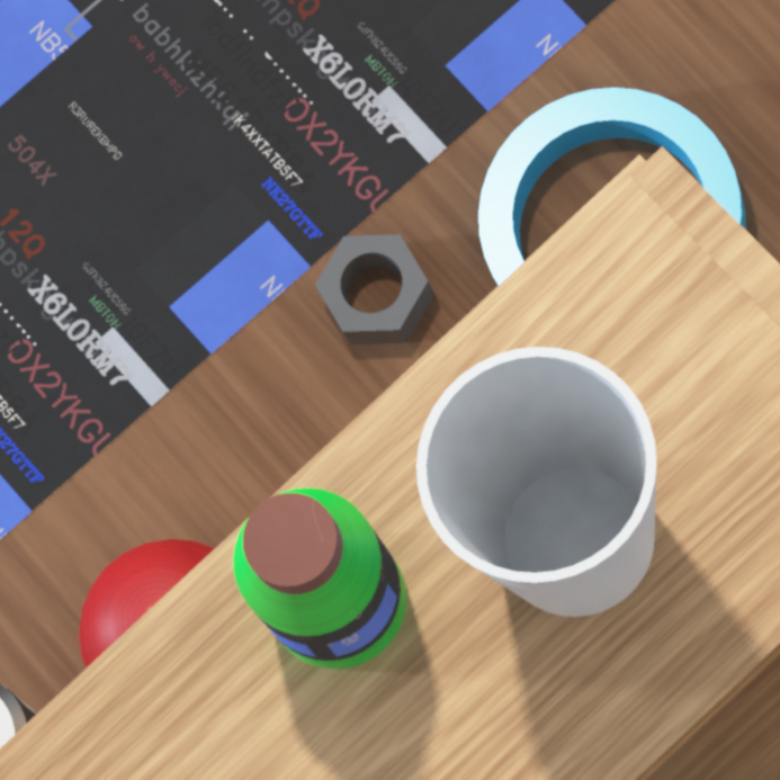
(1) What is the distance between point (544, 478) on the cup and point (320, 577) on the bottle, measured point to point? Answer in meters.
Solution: roughly 0.12 m
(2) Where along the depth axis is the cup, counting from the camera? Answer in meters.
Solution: roughly 1.63 m
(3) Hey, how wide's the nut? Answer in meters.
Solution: roughly 0.04 m
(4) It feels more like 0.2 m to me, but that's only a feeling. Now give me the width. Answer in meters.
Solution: roughly 0.04 m
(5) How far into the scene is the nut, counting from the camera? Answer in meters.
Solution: roughly 1.92 m
